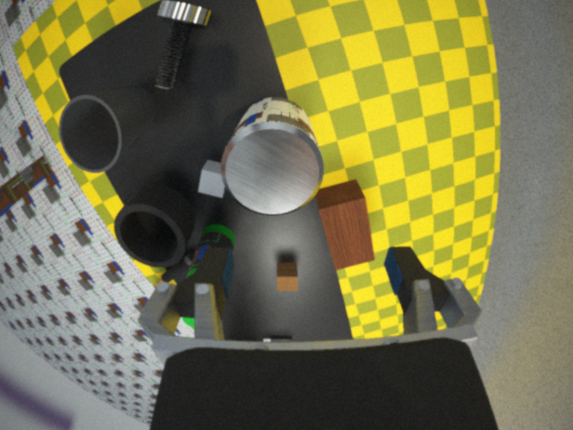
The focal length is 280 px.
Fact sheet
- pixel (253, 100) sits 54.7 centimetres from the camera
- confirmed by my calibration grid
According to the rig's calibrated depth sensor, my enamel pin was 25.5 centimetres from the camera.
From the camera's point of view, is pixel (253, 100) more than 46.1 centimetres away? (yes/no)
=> yes
